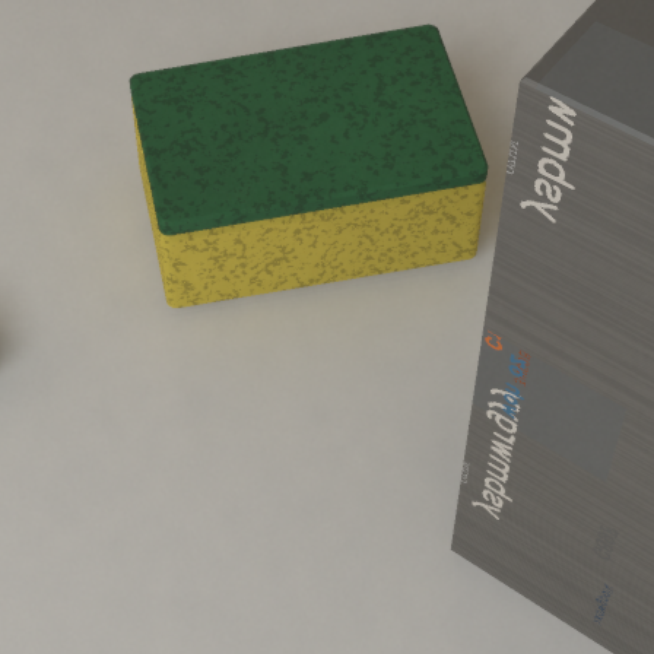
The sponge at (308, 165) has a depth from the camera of 475 mm.
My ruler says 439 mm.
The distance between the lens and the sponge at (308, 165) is 439 mm.
